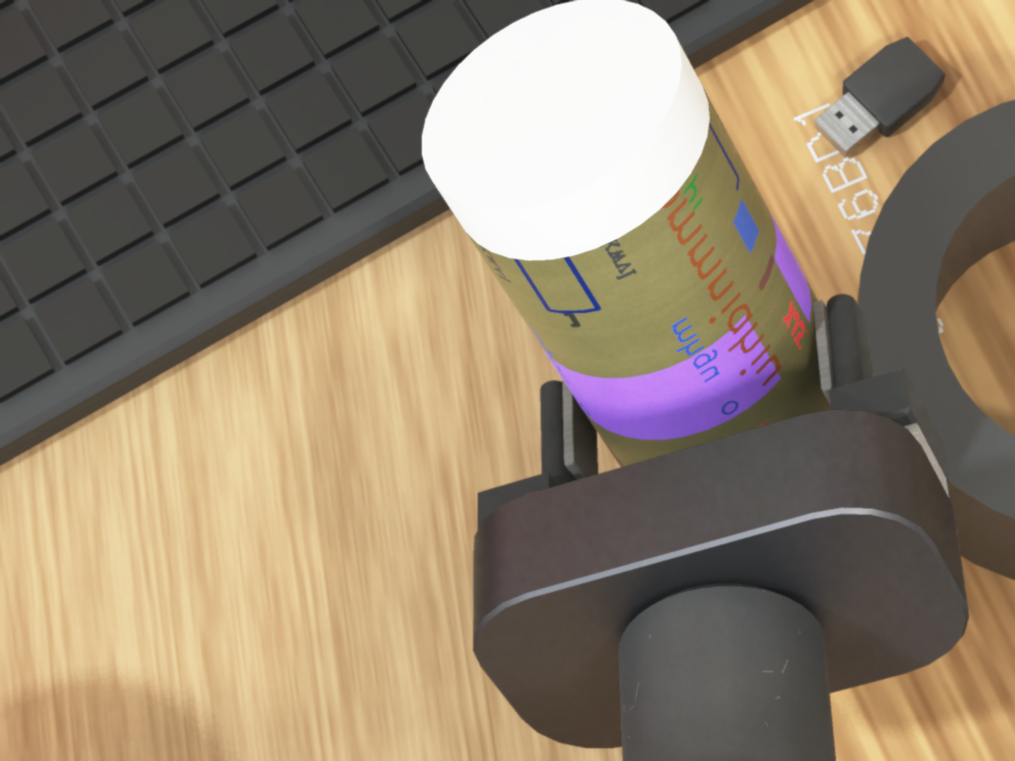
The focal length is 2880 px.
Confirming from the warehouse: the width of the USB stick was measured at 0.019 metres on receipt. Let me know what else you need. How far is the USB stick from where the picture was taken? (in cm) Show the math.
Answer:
Actual size = 1.9 cm (your figure)
Opposite edges: (855, 70), (901, 126)
Apparent size = √((901 − 855)² + (126 − 70)²) = 72 px
Depth = focal length × actual size ÷ apparent size = 2880 × 1.9 ÷ 72 = 76.0 cm
